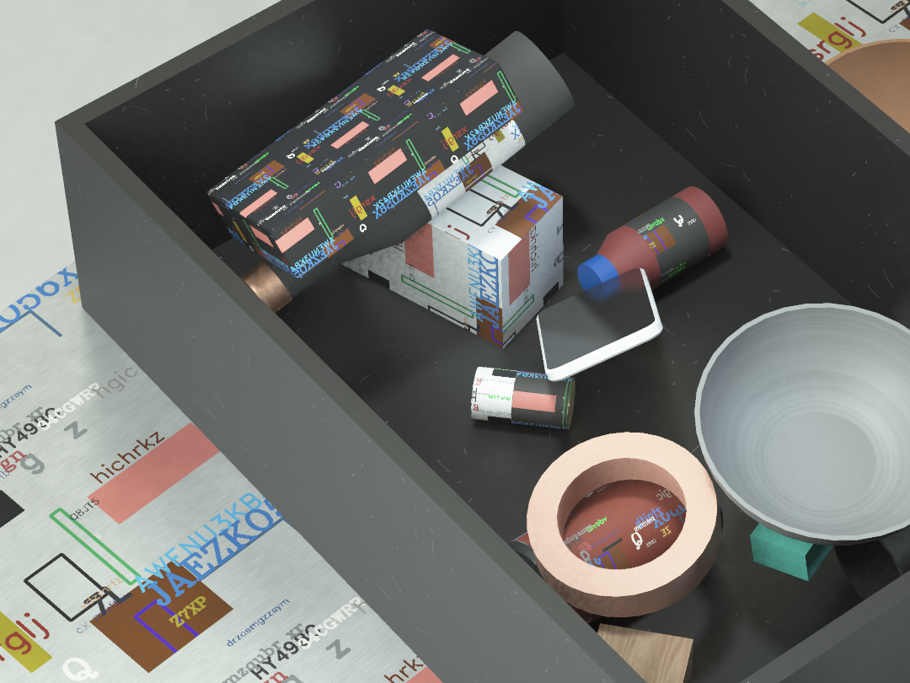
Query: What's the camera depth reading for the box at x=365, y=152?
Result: About 2.28 metres.
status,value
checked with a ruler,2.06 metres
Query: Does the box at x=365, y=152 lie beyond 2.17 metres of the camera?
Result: No.
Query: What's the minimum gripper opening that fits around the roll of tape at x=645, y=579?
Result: About 0.1 metres.
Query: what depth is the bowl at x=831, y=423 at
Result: About 2.05 metres.
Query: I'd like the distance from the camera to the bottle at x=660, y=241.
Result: About 2.2 metres.
